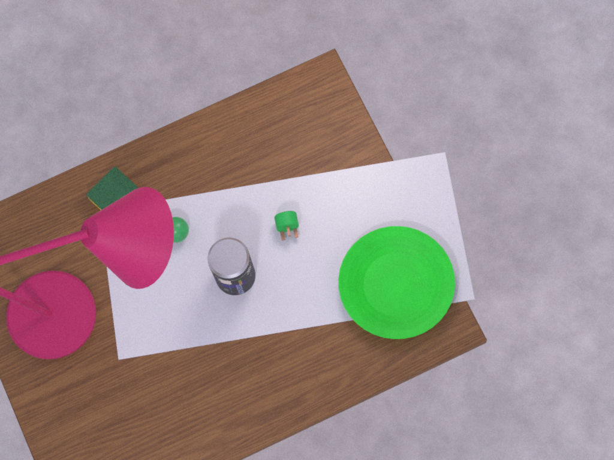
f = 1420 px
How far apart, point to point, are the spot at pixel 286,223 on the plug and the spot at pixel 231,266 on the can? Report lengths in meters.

Straight line: 0.15 m.

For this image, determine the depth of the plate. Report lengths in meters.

The plate sits about 2.32 m away.

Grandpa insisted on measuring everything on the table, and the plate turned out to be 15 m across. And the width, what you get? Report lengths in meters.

15 m can't be right. It looks like about 0.19 m.

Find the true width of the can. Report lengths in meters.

That'd be about 0.06 m.

